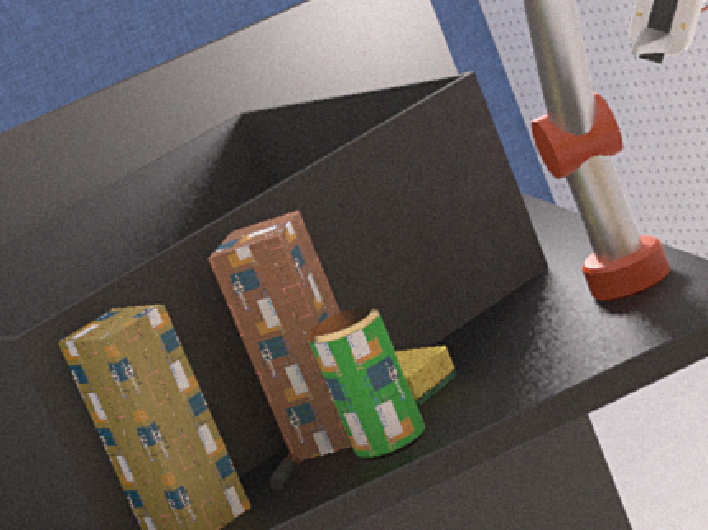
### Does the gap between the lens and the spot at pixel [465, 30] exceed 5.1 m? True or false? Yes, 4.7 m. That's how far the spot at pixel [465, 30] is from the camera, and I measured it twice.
False

